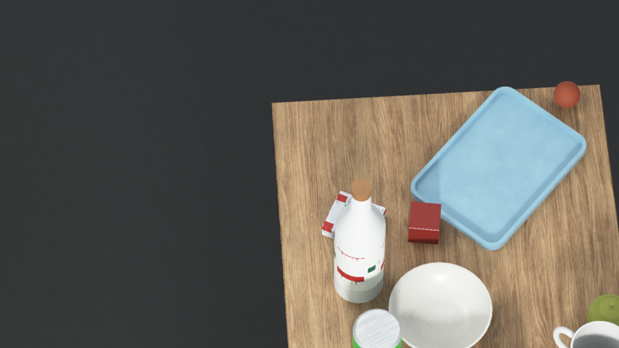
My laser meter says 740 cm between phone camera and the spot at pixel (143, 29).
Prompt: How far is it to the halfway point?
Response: It works out to 370 cm.

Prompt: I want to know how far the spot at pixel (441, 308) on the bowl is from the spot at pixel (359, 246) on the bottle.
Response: It comes to 28 cm.

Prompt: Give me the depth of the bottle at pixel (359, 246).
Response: That's 552 cm.

